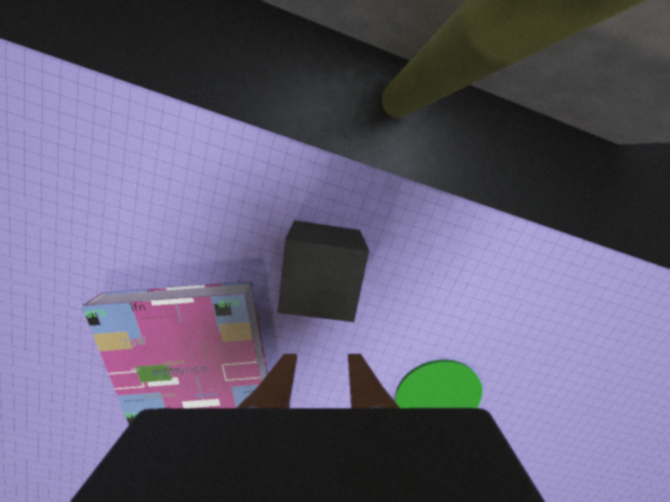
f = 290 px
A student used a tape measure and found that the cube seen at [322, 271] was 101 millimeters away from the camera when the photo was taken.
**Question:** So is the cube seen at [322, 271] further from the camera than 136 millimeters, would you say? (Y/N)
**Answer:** N.

